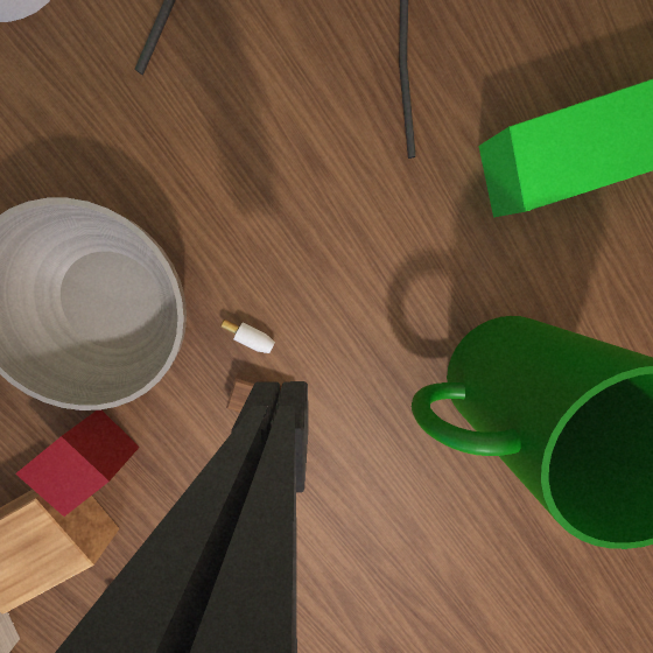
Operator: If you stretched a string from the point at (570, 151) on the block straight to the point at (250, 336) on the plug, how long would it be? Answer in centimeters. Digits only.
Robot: 19.6
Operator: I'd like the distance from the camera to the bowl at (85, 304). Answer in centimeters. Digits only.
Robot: 21.7
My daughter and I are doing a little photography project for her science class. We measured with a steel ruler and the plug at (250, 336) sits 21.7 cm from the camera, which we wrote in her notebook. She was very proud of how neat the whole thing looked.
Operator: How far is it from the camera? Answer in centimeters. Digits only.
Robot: 21.7
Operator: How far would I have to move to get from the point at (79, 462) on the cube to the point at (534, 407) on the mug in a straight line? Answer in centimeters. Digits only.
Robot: 23.7
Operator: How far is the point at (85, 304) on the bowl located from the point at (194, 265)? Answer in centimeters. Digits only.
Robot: 7
